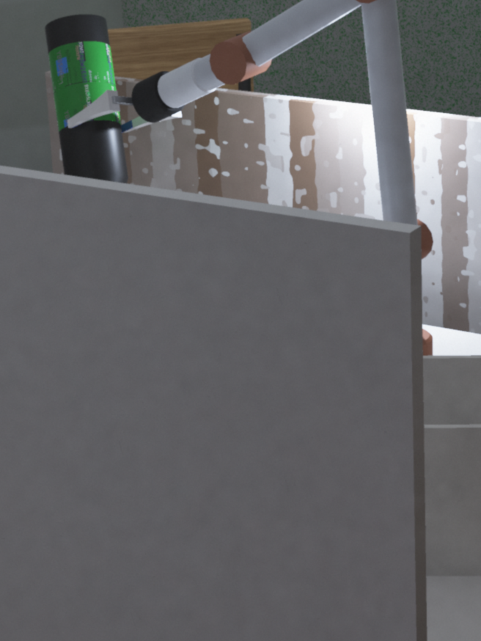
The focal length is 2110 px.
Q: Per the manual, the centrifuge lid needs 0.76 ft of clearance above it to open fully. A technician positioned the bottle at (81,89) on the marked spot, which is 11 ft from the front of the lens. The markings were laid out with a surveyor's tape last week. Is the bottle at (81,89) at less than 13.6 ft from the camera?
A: Yes.
